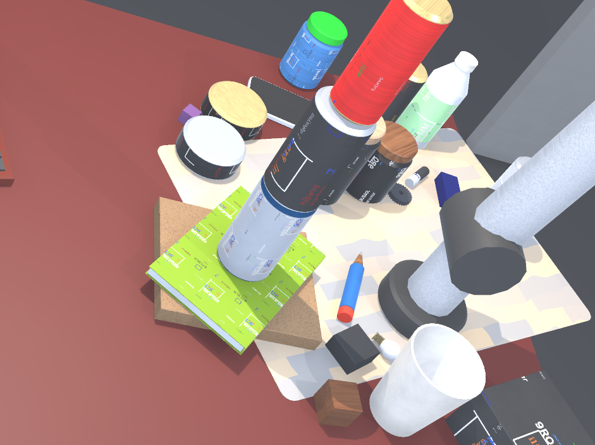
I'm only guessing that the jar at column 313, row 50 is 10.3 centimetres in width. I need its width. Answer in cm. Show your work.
Distance ~ 132.9 cm
Edges: (294, 38), (331, 62)
Apparent size = sqrt((331 - 294)**2 + (62 - 38)**2) = 44 px
Focal length ~ 930 px
Physical size = distance * apparent size / focal length = 132.9 * 44 / 930 = 6.3 cm
